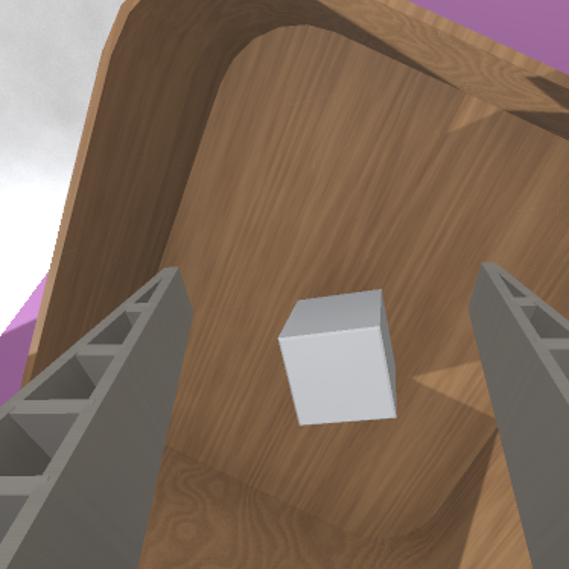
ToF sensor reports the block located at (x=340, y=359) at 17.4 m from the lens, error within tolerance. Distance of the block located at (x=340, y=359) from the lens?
About 17.4 cm, going by the photo. Is 17.4 m a typo?
